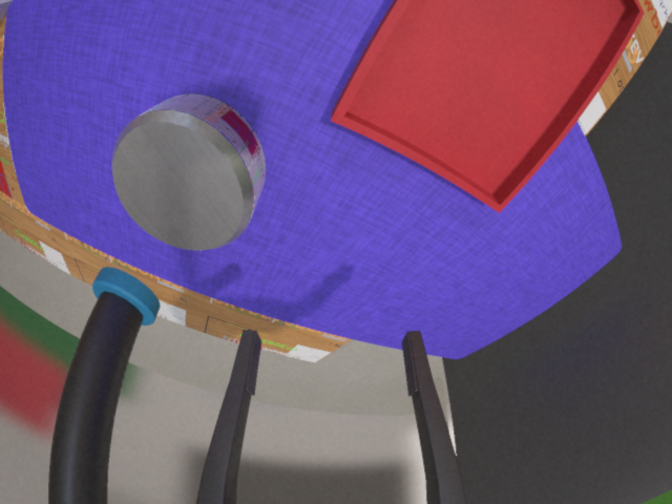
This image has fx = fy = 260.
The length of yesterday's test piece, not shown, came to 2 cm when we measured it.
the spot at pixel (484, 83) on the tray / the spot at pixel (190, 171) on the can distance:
15 cm
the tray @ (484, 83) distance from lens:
10 cm
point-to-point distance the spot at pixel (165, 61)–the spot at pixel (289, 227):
13 cm
